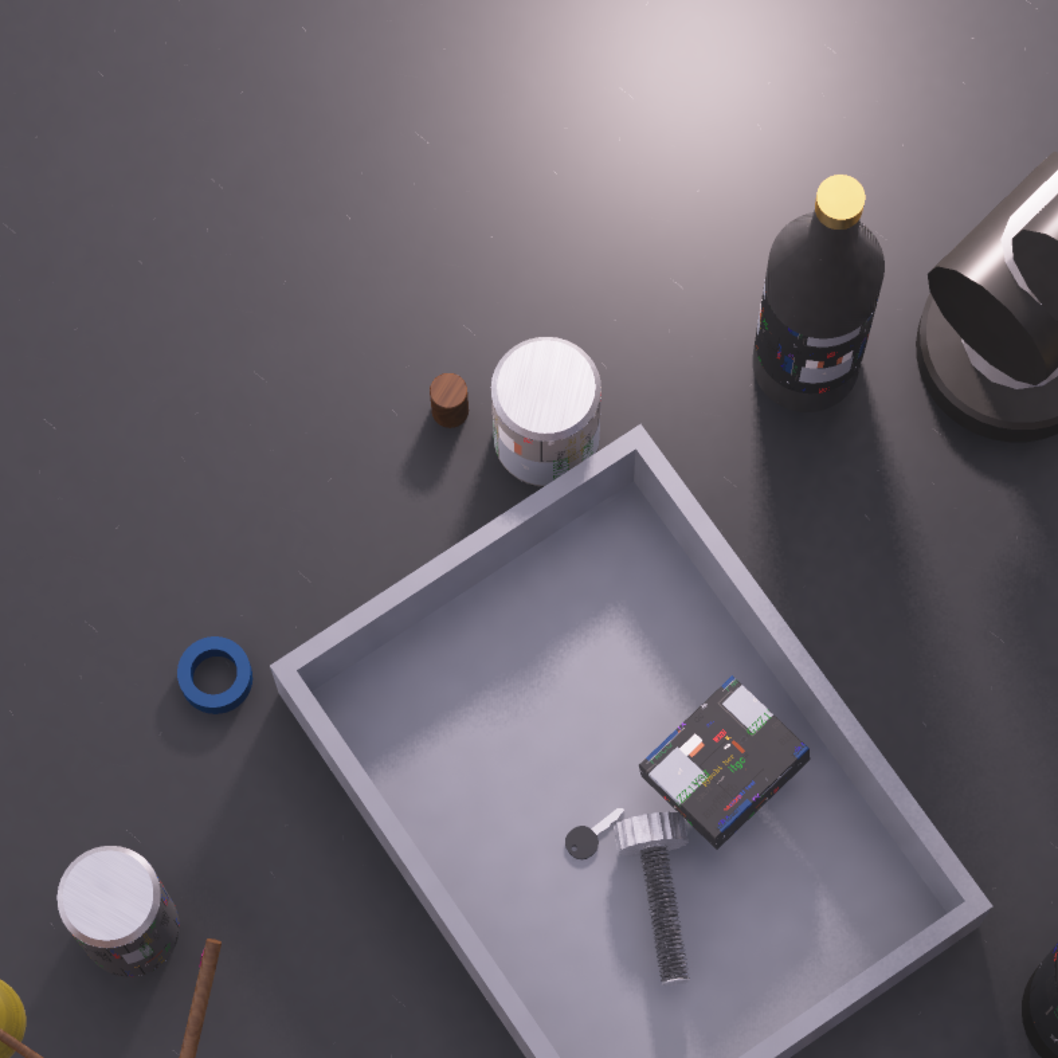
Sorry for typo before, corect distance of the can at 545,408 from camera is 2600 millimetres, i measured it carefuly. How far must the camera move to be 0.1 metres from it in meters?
That would be 2.5 metres.
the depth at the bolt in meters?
The depth is 2.57 metres.
